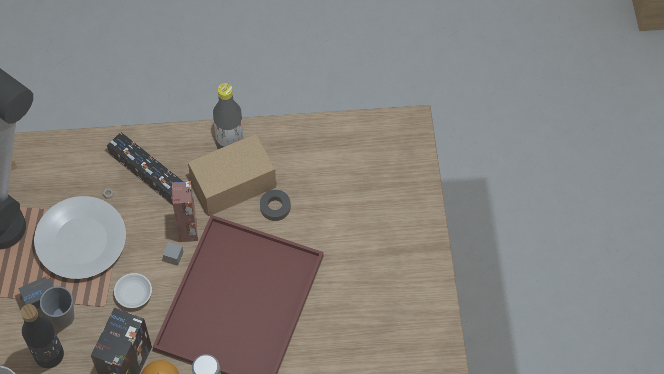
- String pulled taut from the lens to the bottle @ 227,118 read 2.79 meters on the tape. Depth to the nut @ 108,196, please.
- 2.86 meters
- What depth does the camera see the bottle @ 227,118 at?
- 2.79 meters
